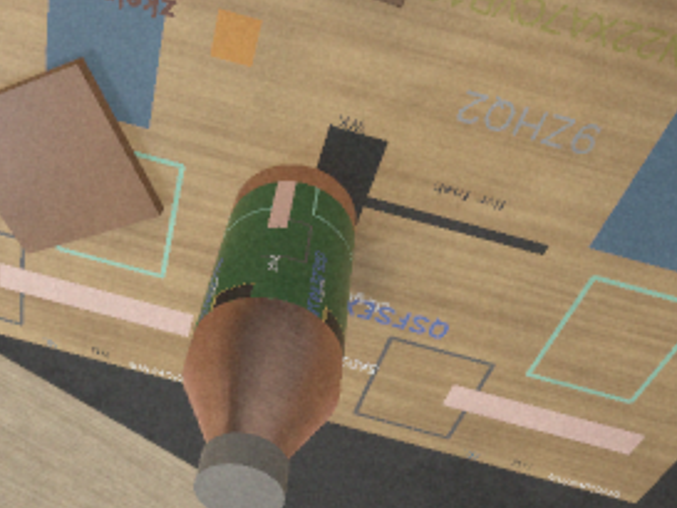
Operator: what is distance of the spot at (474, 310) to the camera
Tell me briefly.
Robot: Maybe 15.8 inches.
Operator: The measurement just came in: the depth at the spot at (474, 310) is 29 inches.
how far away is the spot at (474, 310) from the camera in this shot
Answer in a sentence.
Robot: It's 29 inches away.
